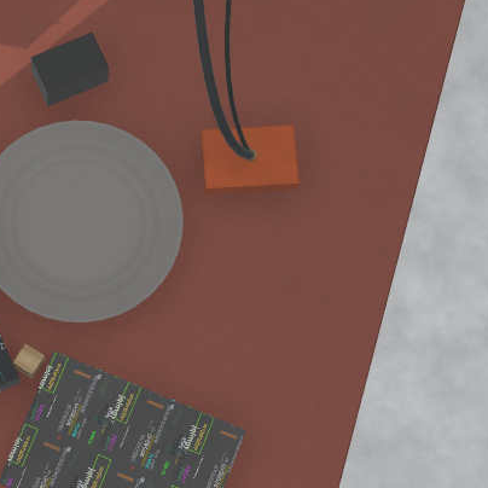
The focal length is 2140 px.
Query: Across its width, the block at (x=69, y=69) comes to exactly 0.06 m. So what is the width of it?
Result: 0.06 m
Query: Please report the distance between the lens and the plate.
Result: 1.79 m
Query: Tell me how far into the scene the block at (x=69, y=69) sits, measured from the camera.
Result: 1.79 m
